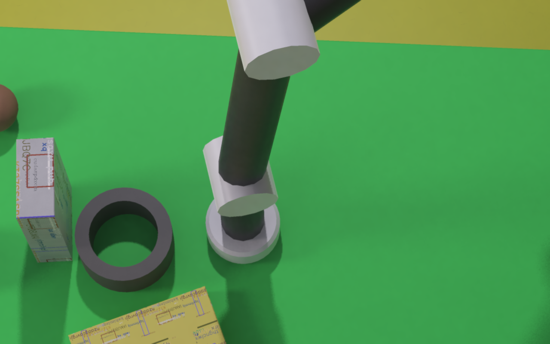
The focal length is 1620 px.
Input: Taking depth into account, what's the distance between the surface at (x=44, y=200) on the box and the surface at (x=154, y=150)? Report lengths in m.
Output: about 0.22 metres
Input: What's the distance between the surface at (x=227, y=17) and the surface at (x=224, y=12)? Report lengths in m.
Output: about 0.01 metres
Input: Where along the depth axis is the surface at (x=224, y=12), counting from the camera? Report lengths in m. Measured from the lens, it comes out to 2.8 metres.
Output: 2.8 metres
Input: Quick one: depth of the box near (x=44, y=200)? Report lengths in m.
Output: about 1.81 metres
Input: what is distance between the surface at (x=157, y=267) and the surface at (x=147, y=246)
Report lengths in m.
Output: about 0.07 metres
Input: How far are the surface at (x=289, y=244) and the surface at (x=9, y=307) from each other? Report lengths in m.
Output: about 0.35 metres
